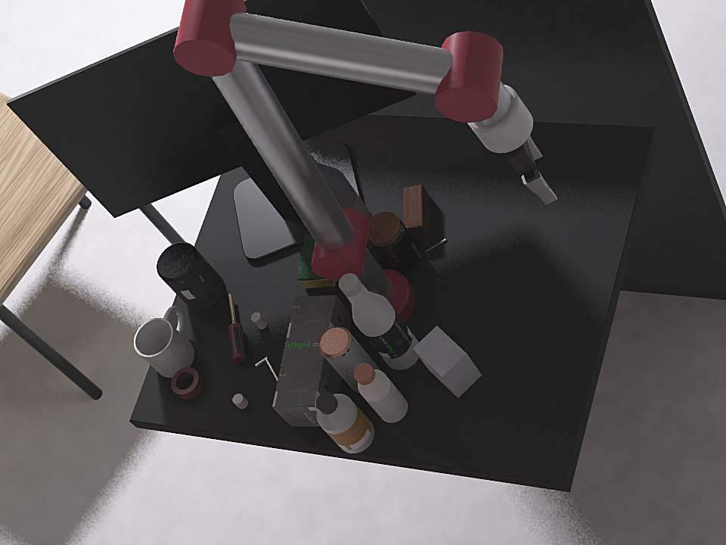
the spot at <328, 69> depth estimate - 2.03 m
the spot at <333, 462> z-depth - 3.44 m
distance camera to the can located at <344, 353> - 2.47 m
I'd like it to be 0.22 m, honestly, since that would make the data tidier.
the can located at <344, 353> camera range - 2.47 m
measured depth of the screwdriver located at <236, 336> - 2.69 m
